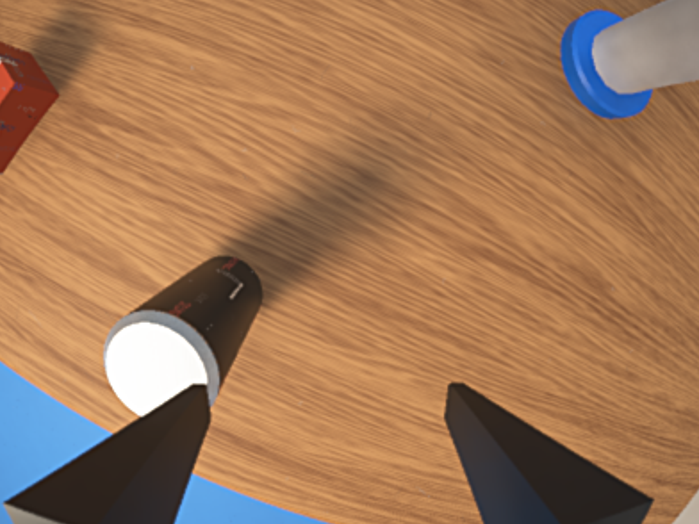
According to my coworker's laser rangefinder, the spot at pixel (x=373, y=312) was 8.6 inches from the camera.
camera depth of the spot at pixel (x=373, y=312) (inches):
8.6
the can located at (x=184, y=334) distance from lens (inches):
4.3
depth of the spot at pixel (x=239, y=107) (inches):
7.6
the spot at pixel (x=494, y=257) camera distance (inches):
8.5
